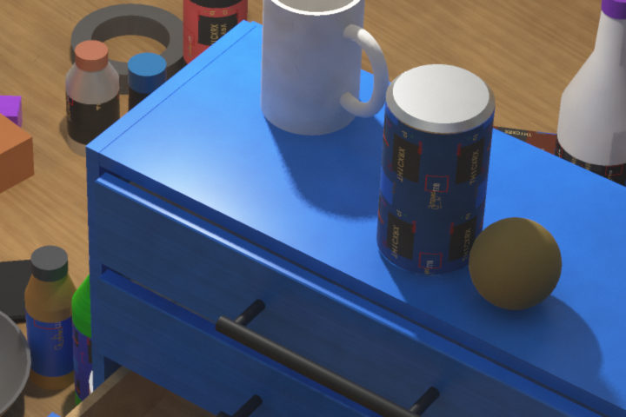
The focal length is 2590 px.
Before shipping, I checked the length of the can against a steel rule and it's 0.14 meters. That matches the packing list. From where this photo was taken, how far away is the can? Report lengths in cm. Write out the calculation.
True span = 14.0 cm (your figure)
Endpoints: (423, 274), (444, 64)
Span in pixels = √((444 - 423)² + (274 - 64)²) = 211 px
Distance from the camera = focal length × true span / span in pixels = 2590 × 14.0 / 211 = 171.8 cm
